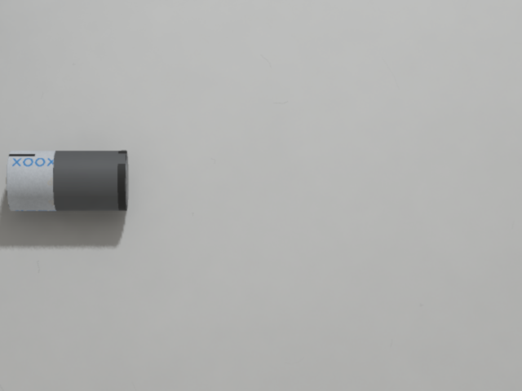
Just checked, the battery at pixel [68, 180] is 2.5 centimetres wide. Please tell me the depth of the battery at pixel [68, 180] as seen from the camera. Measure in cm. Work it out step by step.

Physical span ≈ 2.5 cm (given)
Edge pixels: (67, 151), (67, 210)
Span in pixels = 210 - 151 = 59 px
Focal length ≈ 960 px
Distance = focal length · physical span / span in pixels = 960 · 2.5 / 59 = 40.7 cm
